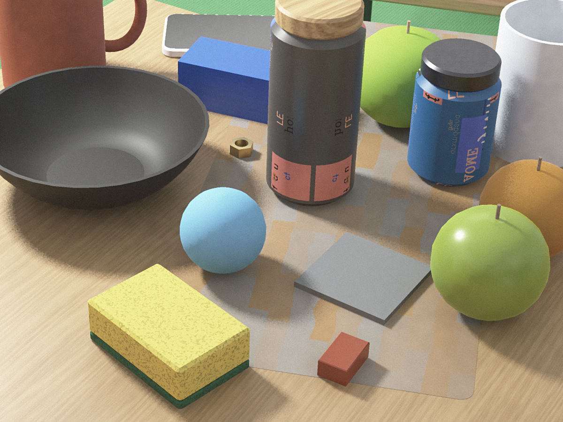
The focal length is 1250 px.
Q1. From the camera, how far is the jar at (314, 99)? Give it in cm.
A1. 84.1 cm

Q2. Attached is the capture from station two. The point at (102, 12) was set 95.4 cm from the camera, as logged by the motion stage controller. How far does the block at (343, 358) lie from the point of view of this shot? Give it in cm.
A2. 71.5 cm

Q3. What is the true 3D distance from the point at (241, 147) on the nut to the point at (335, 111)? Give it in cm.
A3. 11.2 cm

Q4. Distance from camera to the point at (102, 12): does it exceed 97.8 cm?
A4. no

